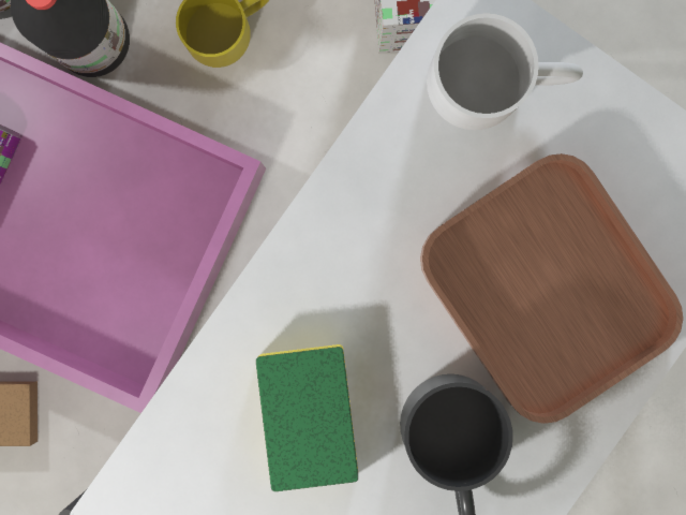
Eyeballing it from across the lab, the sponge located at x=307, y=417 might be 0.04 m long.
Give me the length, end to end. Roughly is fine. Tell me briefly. It's about 0.1 m long.
